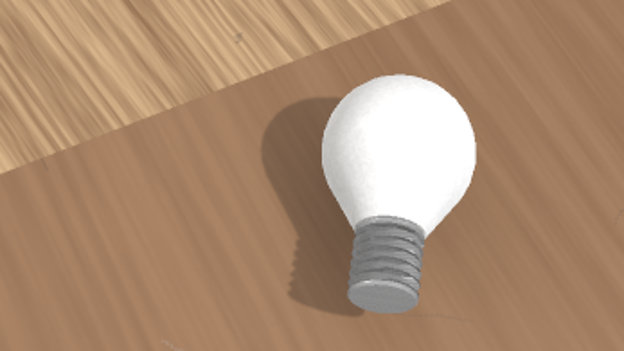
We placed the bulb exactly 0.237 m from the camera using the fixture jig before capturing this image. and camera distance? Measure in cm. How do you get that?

Depth ≈ 23.7 cm (your figure)
Answer: 23.7 cm
